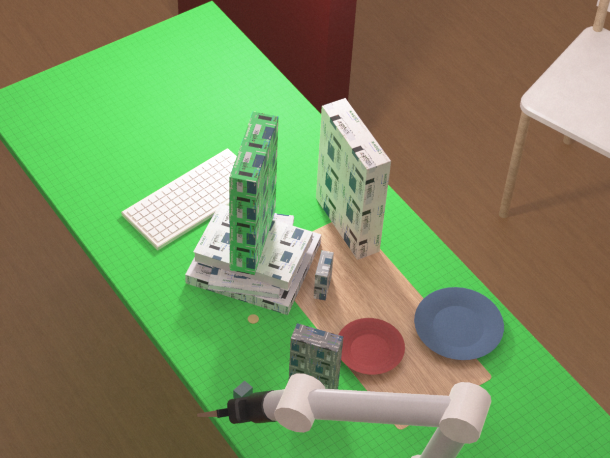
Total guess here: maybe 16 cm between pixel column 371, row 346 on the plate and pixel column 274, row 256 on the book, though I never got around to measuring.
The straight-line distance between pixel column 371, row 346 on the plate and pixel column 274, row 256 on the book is 28 cm.
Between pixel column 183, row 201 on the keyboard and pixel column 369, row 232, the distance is 43 cm.
